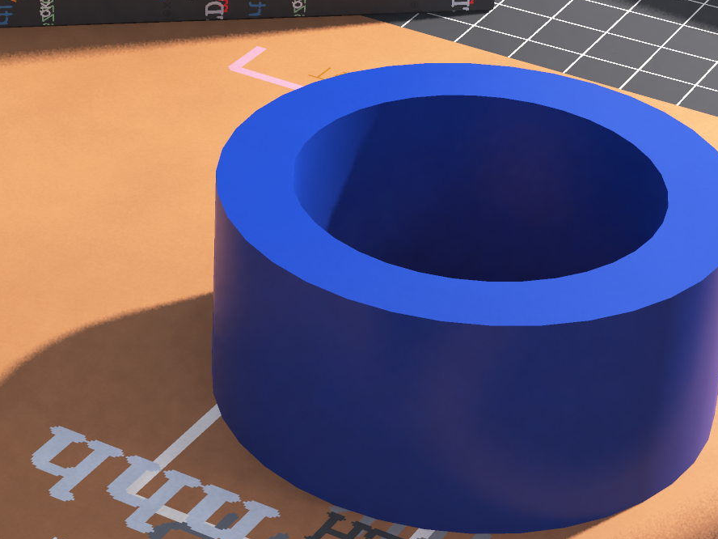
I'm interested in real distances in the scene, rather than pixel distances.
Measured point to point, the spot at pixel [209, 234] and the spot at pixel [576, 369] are 13.4 cm apart.
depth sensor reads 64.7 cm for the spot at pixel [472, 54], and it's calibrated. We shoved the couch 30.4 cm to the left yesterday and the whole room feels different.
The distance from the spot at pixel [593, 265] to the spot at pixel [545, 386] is 8.2 cm.
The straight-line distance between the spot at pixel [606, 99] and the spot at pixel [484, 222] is 3.9 cm.
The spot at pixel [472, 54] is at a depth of 64.7 cm.
